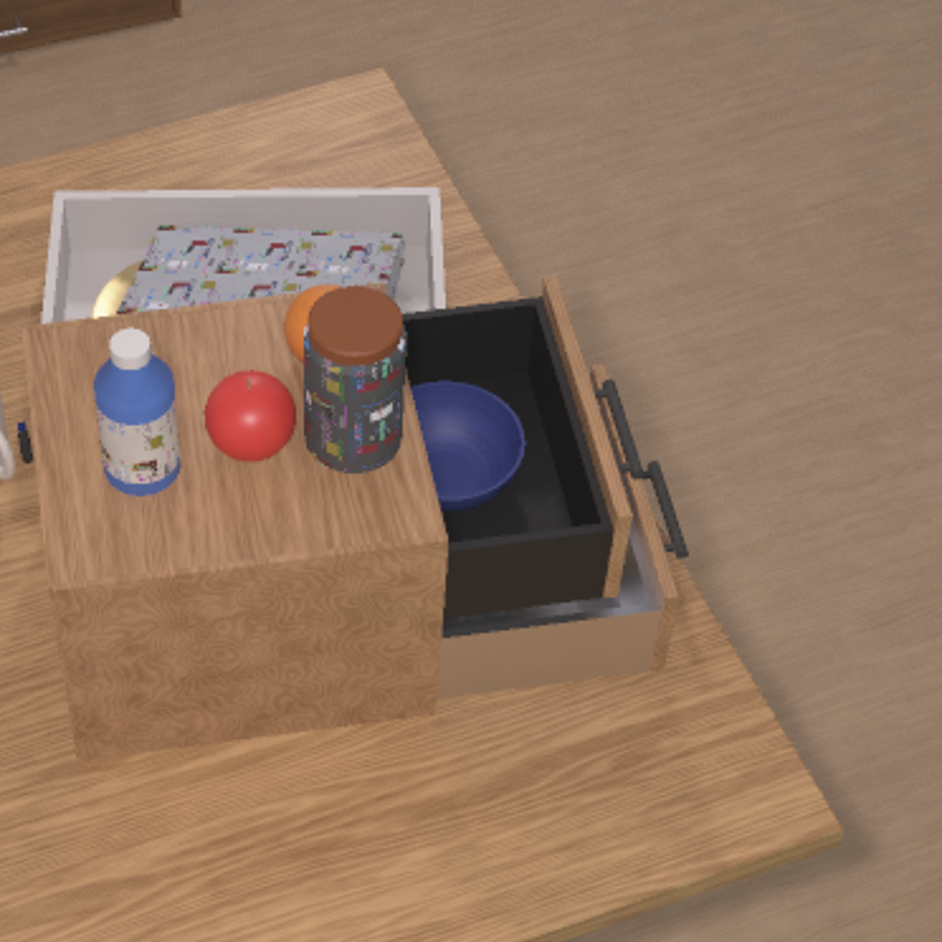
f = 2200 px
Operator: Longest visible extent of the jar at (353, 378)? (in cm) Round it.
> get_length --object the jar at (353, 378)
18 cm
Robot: 18 cm
